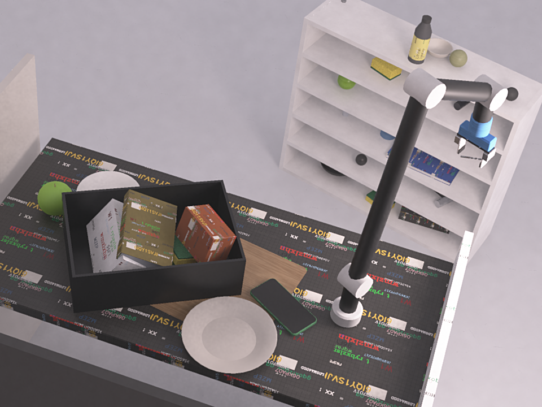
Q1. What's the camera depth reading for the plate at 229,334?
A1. It's 2.18 meters away.

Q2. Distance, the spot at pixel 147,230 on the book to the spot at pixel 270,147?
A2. Somewhere around 1.62 meters.

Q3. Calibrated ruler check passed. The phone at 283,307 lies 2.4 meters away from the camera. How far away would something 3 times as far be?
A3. It works out to 7.2 meters.

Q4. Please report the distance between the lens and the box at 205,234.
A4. 2.34 meters from the camera.

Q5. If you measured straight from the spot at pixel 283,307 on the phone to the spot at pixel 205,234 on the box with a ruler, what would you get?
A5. I get 0.27 meters.

